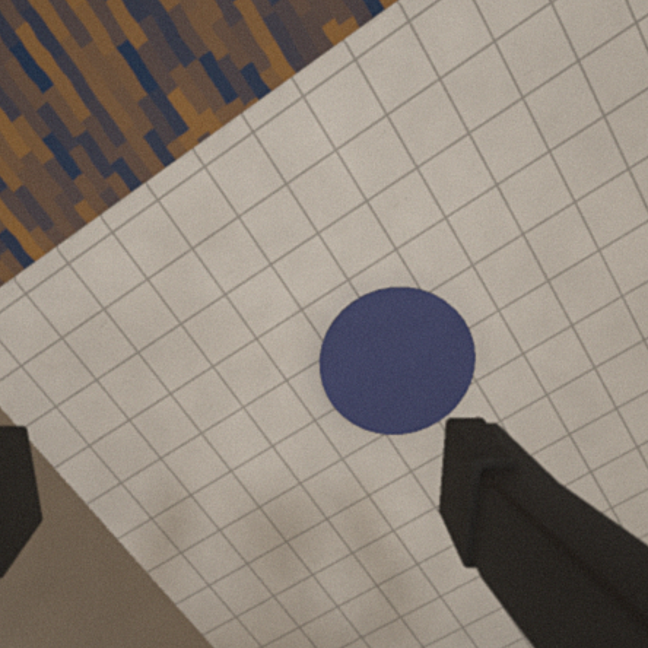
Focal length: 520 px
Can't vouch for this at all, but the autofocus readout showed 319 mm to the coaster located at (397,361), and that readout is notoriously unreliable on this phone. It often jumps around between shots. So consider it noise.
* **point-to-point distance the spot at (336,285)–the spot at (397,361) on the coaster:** 54 mm.
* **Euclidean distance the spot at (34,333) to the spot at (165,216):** 100 mm.
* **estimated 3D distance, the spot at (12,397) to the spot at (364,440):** 204 mm.
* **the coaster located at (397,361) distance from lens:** 291 mm.
